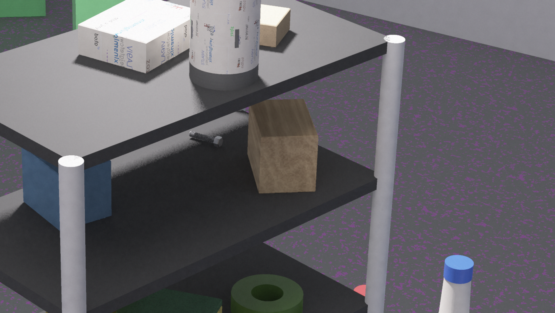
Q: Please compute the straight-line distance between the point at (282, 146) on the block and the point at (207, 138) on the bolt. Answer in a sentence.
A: That's roughly 13 centimetres.
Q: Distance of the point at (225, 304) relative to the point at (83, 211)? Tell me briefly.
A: 37 centimetres
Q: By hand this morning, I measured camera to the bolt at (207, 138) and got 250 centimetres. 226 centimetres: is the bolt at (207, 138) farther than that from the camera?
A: Yes.
